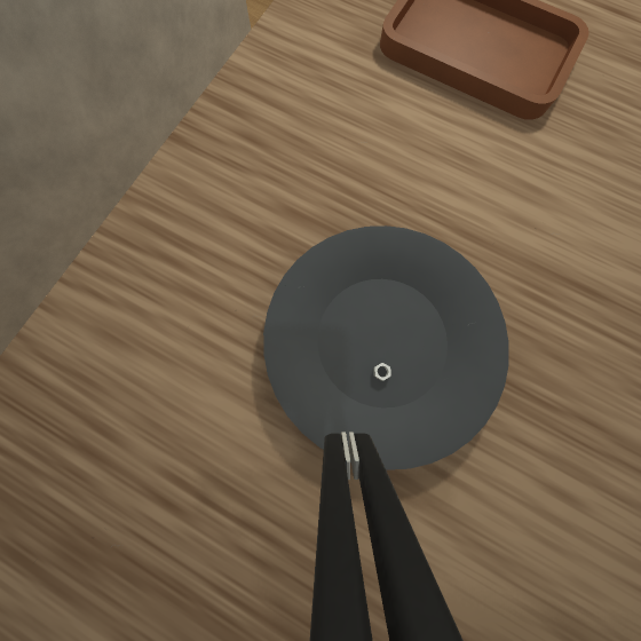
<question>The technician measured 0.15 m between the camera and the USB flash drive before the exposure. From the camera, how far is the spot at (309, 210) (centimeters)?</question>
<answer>22.9</answer>
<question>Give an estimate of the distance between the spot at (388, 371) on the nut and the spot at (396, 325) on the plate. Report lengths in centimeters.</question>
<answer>3.1</answer>
